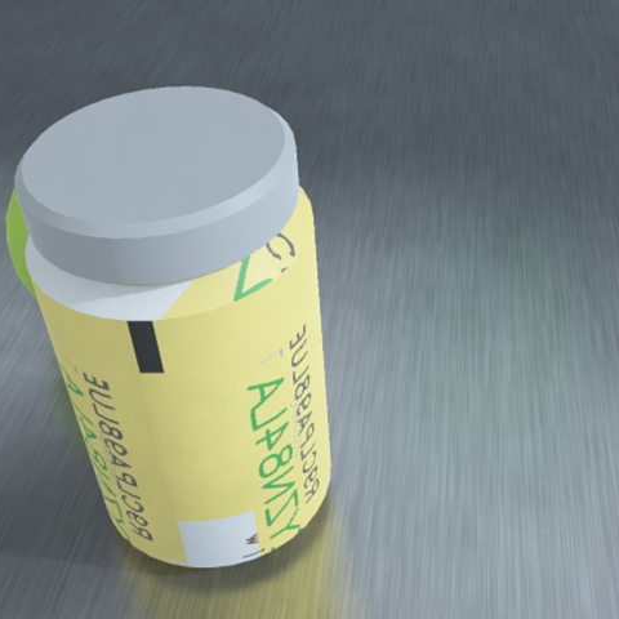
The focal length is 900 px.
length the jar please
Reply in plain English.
Approximately 4.7 inches.
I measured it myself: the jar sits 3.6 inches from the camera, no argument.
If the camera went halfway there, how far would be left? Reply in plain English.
That comes to 1.8 inches.
